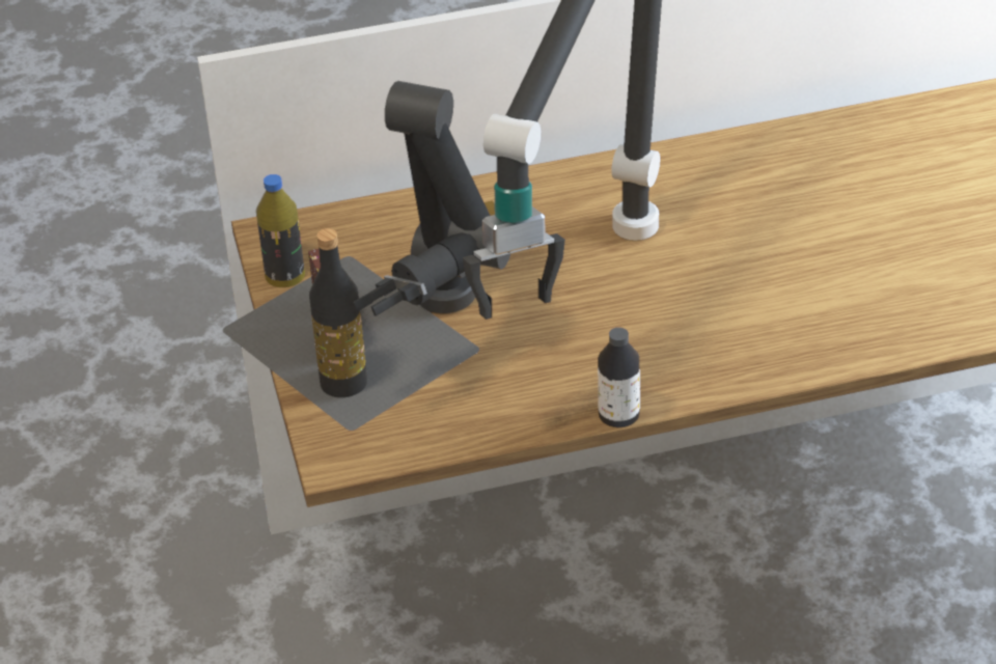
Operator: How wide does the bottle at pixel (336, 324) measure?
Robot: 0.07m.
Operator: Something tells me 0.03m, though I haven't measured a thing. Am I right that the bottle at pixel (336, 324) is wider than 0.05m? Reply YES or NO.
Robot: YES.
